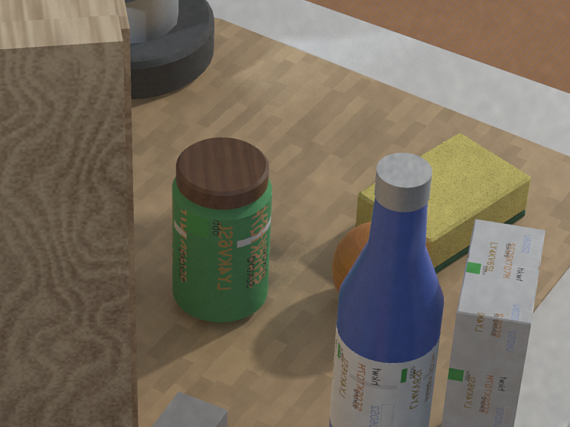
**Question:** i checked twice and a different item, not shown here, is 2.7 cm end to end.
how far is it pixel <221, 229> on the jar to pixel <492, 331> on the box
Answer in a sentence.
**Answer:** They're about 23.1 cm apart.

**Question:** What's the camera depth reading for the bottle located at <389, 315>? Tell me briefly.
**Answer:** About 101.5 cm from the camera.

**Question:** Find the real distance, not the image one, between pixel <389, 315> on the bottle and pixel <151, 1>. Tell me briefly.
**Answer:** About 45.8 cm.

